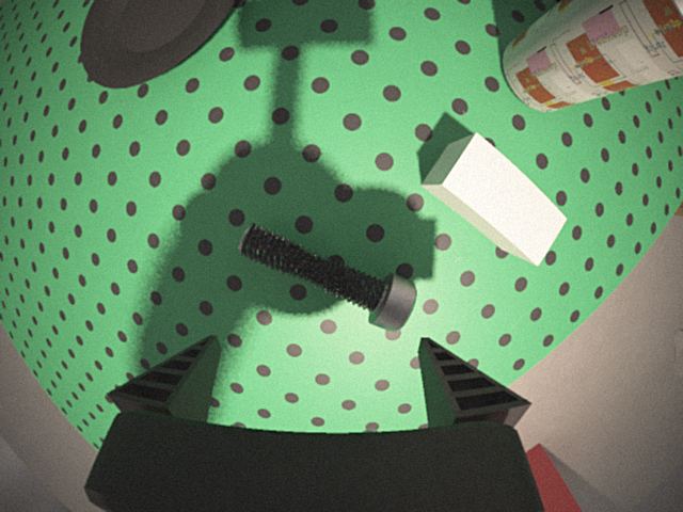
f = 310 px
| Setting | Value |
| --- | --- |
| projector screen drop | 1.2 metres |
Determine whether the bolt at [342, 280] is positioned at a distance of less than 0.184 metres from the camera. Yes.
